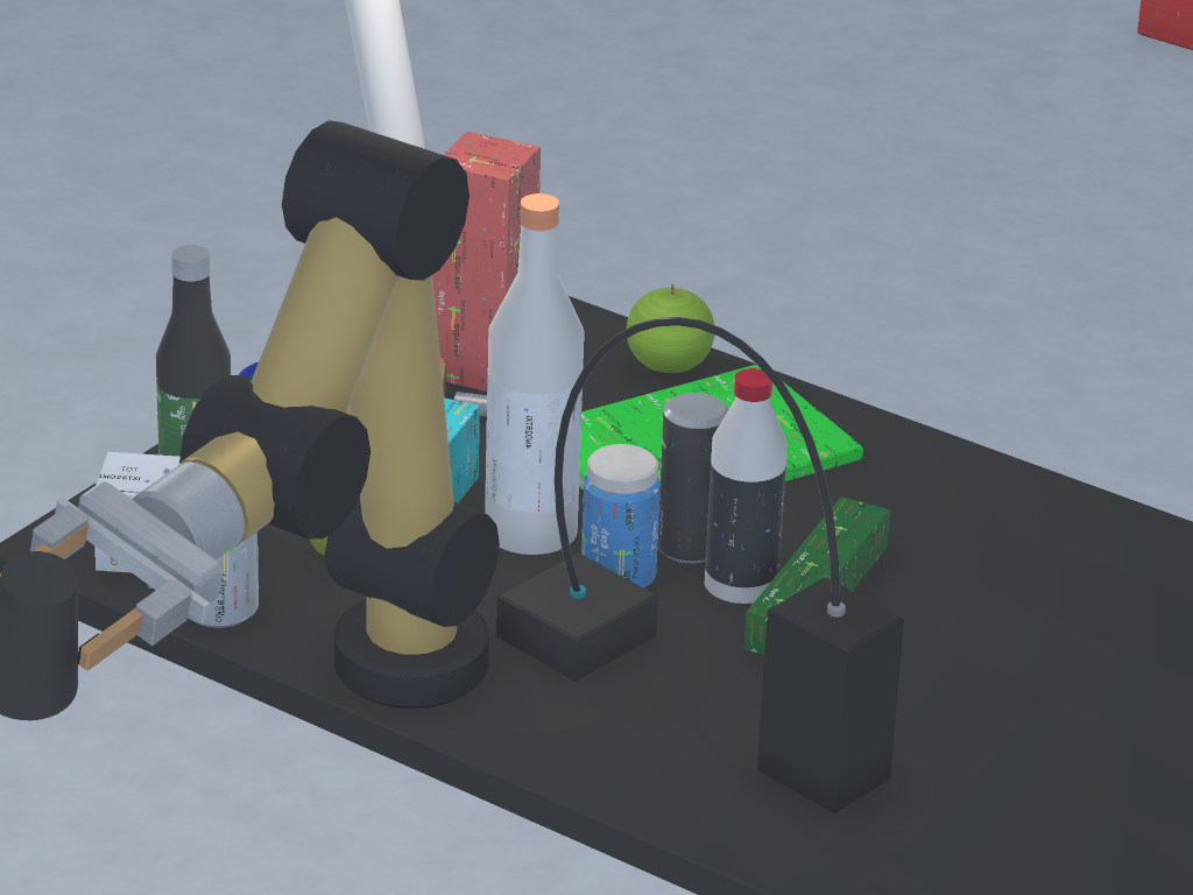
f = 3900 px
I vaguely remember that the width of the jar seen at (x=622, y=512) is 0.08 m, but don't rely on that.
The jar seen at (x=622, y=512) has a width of 0.06 m.
